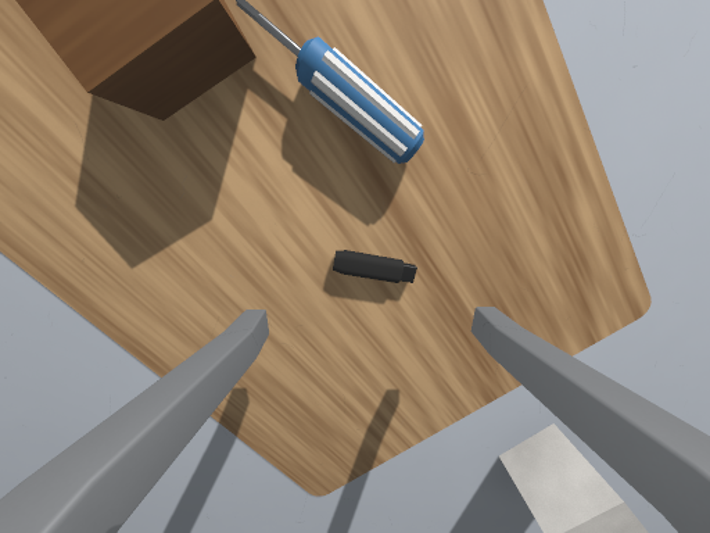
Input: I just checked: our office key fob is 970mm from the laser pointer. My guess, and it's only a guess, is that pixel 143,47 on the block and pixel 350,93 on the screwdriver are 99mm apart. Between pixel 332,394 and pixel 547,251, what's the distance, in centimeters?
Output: 17.6 centimetres
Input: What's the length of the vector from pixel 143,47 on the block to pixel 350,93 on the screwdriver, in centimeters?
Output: 7.4 centimetres
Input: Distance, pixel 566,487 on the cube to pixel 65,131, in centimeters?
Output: 37.3 centimetres
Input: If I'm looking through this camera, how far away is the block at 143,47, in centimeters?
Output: 8.4 centimetres
